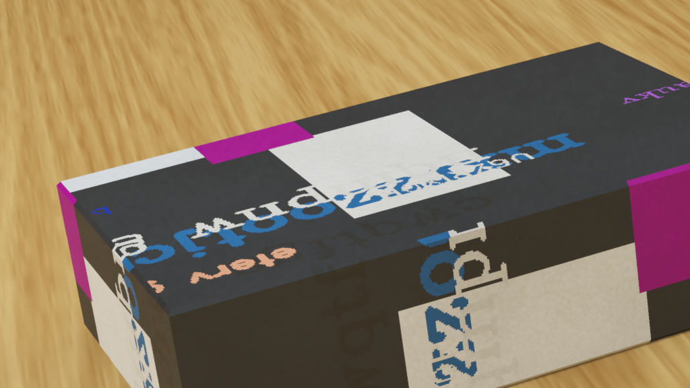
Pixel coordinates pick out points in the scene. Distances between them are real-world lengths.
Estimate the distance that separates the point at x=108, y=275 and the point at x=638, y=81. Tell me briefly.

About 4.4 inches apart.

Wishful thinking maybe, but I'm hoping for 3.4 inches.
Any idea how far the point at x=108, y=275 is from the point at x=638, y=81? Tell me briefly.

roughly 4.4 inches

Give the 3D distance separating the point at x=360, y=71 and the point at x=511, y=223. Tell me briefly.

Somewhere around 7.8 inches.

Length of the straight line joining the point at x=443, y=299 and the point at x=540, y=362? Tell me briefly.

The distance is about 0.9 inches.

